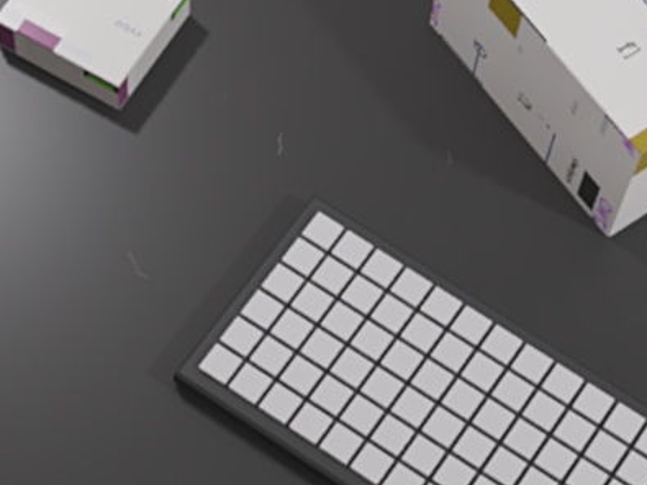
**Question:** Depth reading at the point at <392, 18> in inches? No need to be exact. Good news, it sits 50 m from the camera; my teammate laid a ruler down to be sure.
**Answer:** About 50 inches, going by the photo. Is 50 m a typo?

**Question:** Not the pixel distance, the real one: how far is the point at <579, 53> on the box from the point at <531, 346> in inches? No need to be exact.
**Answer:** ~6 inches

